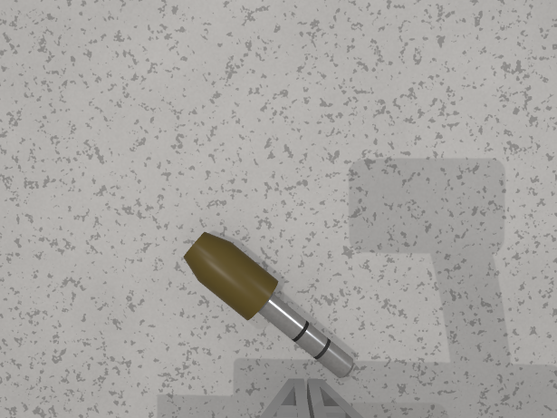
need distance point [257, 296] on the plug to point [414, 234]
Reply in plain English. The distance from point [257, 296] on the plug to point [414, 234] is 1.8 inches.
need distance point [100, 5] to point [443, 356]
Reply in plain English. The direct distance between point [100, 5] and point [443, 356] works out to 5.3 inches.
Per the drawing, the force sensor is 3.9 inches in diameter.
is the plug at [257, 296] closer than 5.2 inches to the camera Yes.
